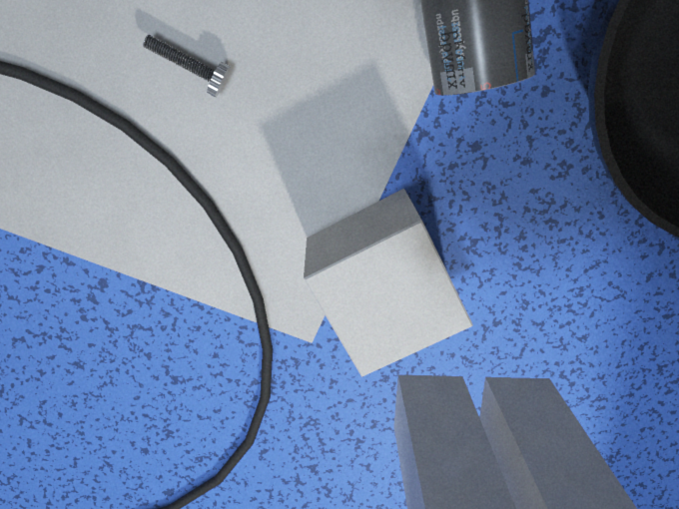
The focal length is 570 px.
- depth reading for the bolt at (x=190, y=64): 19.7 centimeters
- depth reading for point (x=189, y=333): 24.2 centimeters
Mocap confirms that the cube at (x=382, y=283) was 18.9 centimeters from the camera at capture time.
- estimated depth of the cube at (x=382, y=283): 18.9 centimeters
